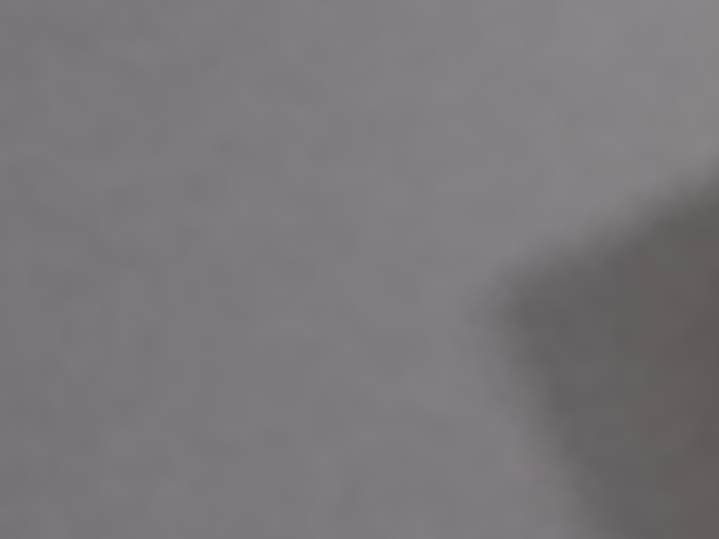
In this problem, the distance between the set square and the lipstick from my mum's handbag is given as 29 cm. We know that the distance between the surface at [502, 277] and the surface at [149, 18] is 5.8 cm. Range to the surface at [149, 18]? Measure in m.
It's 0.152 m away.
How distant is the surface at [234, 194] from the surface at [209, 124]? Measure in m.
Straight line: 0.01 m.
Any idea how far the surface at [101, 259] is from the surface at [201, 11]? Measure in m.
Straight line: 0.035 m.
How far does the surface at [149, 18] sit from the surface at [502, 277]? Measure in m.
I get 0.058 m.
